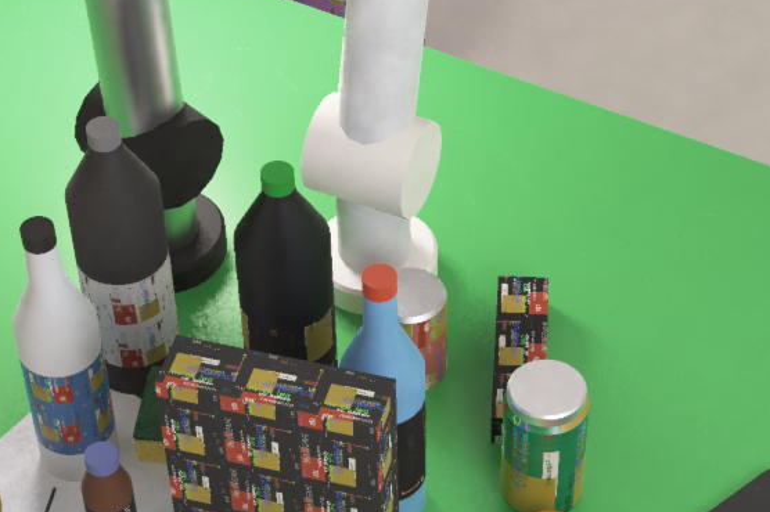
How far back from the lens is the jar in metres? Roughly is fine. Approx. 2 m.
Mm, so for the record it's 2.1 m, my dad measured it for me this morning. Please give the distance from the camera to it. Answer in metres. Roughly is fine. 2.1 m.
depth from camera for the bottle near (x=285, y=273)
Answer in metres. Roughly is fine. Approx. 2.1 m.
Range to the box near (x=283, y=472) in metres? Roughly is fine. Approx. 2 m.
